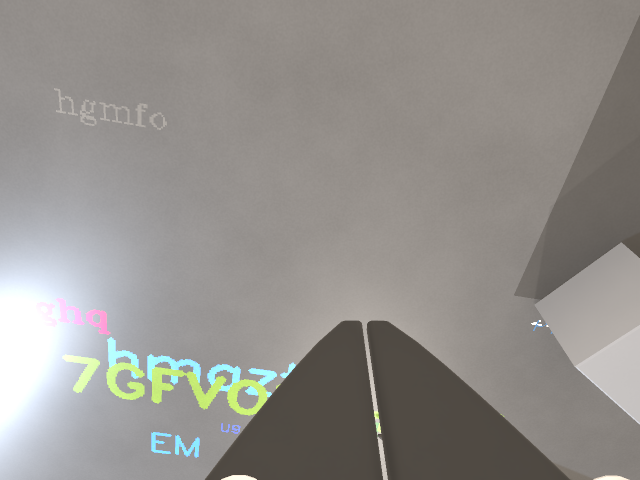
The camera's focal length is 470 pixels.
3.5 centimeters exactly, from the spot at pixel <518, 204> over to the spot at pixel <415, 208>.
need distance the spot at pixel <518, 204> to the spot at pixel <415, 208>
3.5 centimeters

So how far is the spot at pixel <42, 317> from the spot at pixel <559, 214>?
19.8 centimeters

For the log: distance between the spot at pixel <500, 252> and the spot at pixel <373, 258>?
4.6 centimeters

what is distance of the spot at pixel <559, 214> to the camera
16.3 centimeters

